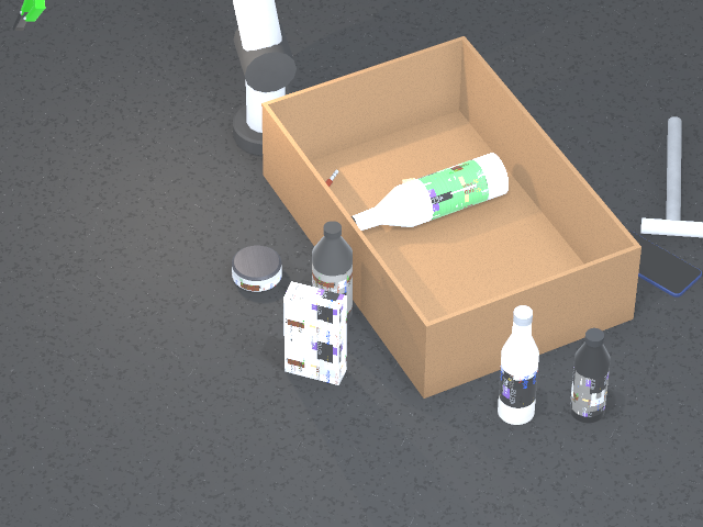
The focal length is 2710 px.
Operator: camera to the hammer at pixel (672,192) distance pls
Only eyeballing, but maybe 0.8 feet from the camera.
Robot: Maybe 15.5 feet.
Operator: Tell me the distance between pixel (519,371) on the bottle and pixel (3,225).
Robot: Around 3.2 feet, point to point.
